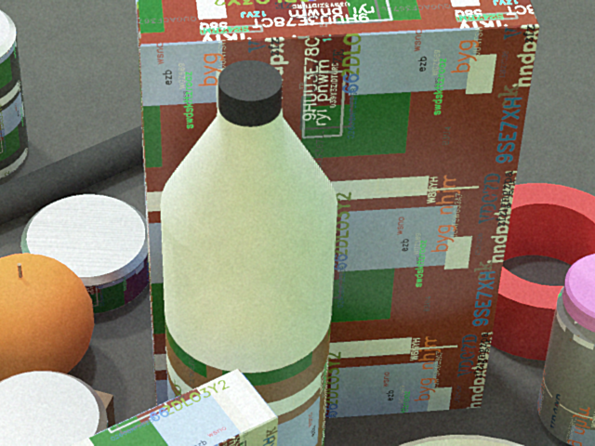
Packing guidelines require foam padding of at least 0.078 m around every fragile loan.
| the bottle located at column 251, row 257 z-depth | 0.822 m |
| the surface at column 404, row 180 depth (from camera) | 0.924 m |
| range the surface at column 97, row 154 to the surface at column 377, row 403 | 0.281 m |
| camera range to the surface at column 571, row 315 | 0.981 m |
